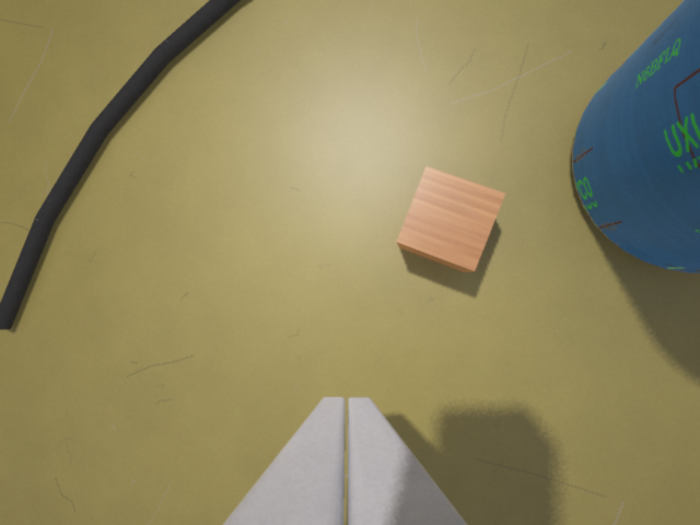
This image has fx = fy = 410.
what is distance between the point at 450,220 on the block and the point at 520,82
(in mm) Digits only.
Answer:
63
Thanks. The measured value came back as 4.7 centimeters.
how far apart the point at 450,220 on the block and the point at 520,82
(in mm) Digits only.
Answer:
47
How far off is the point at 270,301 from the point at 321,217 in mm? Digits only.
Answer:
28
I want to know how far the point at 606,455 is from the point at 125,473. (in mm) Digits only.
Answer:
132
